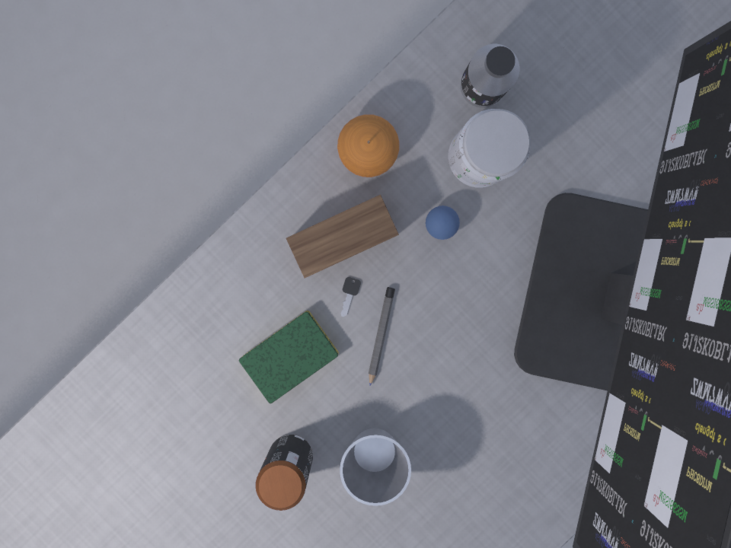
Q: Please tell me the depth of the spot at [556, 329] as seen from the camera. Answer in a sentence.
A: It's roughly 40.5 in from the lens.
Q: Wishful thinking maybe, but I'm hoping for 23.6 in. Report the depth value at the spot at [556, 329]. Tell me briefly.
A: Somewhere near 40.5 in.
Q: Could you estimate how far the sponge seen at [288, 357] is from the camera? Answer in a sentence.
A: Its depth is about 40 in.
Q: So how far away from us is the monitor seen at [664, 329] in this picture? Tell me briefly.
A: Maybe 31 in.
